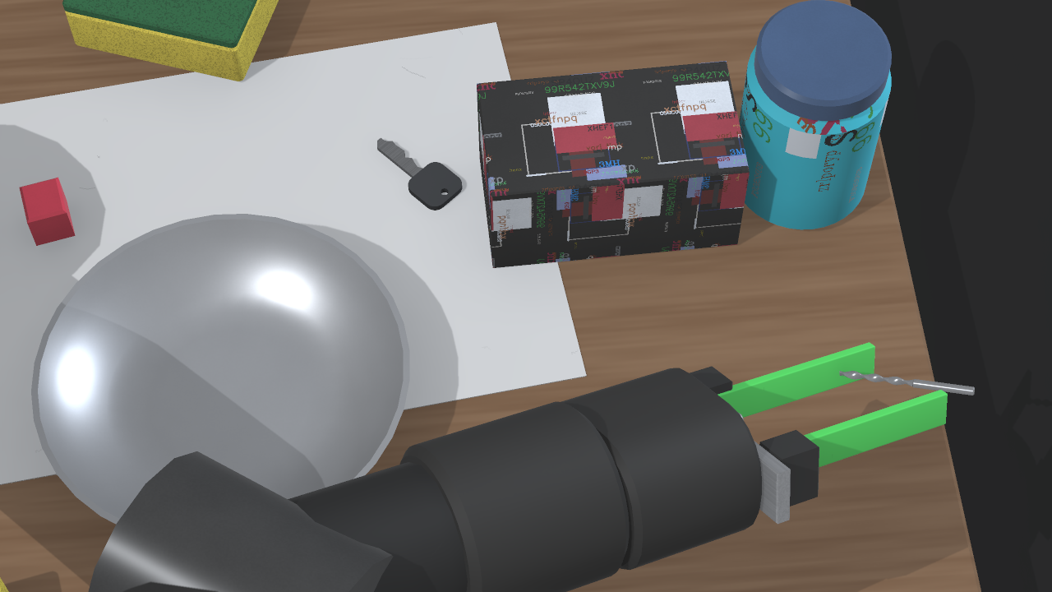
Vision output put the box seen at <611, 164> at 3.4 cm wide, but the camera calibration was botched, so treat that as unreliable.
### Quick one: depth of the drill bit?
roughly 76.6 cm

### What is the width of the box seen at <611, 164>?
roughly 12.4 cm

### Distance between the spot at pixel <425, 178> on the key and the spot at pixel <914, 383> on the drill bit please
roughly 31.2 cm

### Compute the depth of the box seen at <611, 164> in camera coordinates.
roughly 91.3 cm

